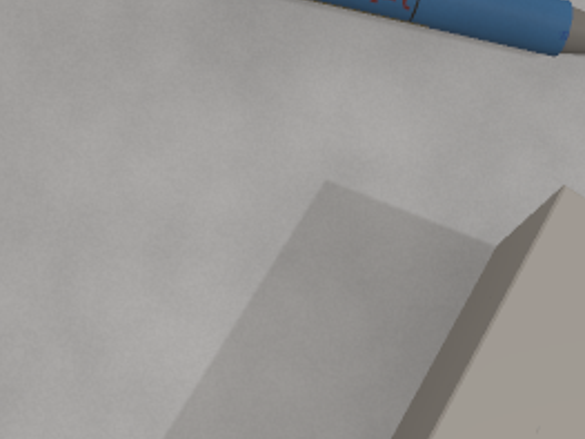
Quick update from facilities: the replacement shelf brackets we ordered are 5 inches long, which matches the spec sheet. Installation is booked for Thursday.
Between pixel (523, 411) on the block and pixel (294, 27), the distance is 4 inches.
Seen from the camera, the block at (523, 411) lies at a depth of 10 inches.
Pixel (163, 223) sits 11 inches from the camera.
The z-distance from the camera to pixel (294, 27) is 12 inches.
